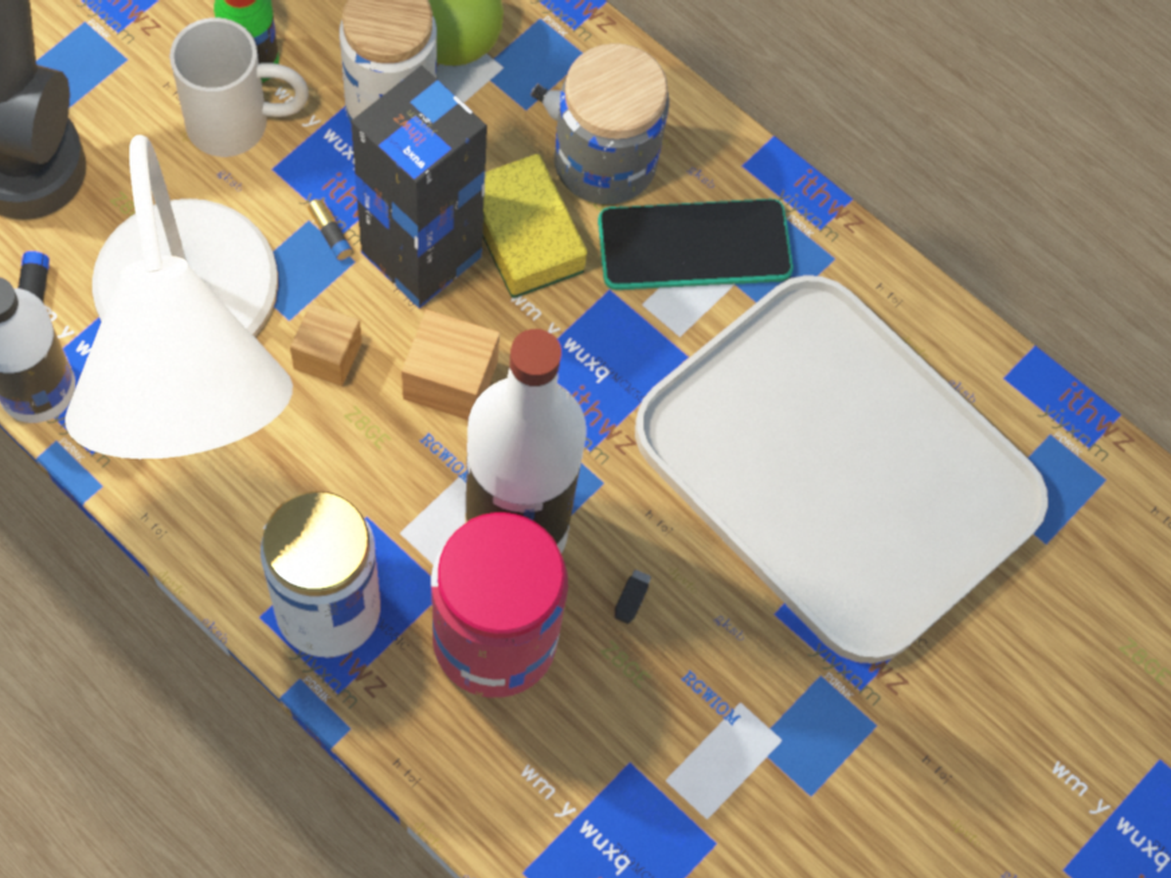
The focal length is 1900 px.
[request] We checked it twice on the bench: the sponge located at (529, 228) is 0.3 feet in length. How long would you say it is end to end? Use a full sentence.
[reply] The overall length of the sponge located at (529, 228) works out to 0.3 feet.
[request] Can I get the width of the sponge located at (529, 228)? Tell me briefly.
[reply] The sponge located at (529, 228) has a width of 0.2 feet.
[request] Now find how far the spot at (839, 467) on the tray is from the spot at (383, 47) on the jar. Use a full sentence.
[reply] The spot at (383, 47) on the jar and the spot at (839, 467) on the tray are 1.4 feet apart.
